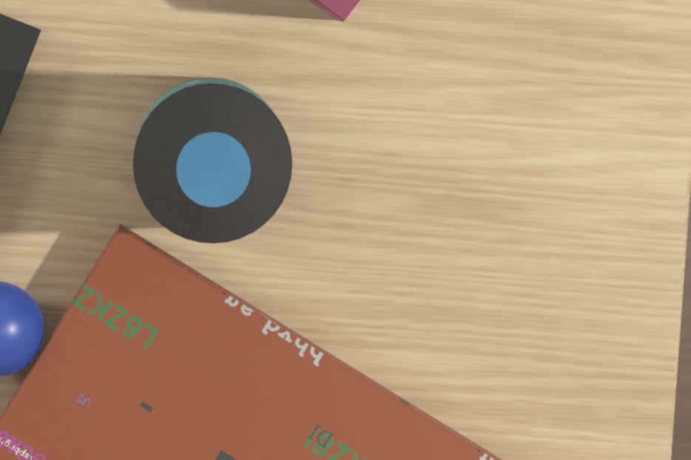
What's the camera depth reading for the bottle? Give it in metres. 1.57 metres
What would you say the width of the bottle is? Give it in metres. 0.07 metres
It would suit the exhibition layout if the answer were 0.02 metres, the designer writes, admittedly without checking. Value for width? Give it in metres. 0.07 metres
